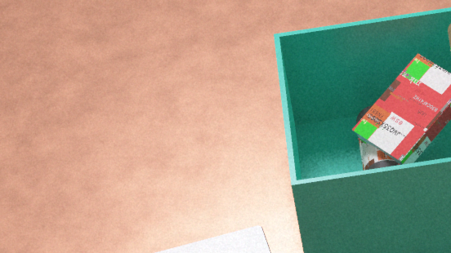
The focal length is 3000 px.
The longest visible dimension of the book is 0.6 feet.
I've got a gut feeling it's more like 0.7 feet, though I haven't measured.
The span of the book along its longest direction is 0.6 feet.
